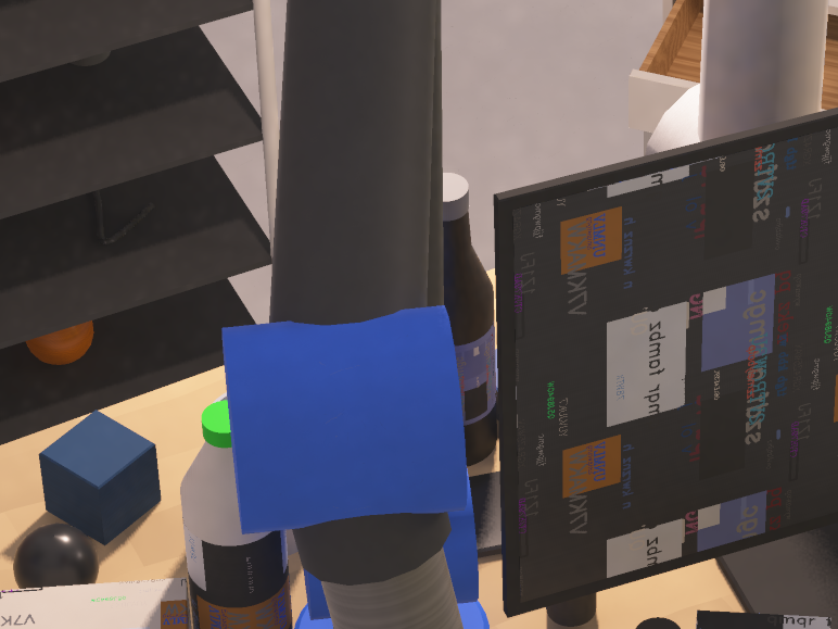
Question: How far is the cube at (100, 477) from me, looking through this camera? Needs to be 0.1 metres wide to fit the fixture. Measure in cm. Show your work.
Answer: True size ≈ 8.5 cm
Opposite edges: (53, 514), (146, 439)
Size in pixels = √((146 - 53)² + (514 - 439)²) = 119 px
Focal length ≈ 3840 px
Distance from the camera = focal length × true size / size in pixels = 3840 × 8.5 / 119 = 274.3 cm
